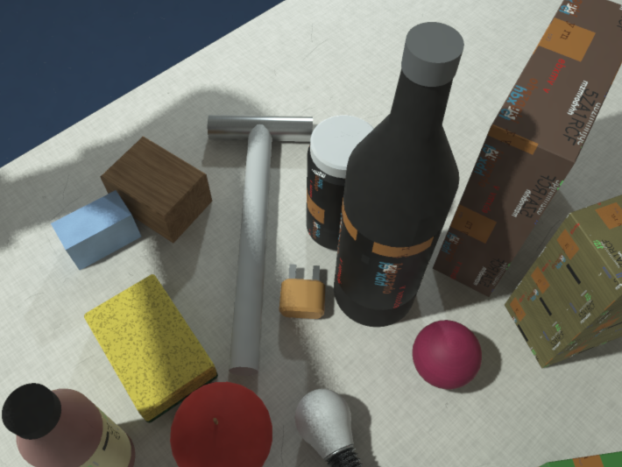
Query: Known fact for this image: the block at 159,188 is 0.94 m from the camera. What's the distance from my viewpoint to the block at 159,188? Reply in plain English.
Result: The z-distance from the camera to the block at 159,188 is 0.94 m.
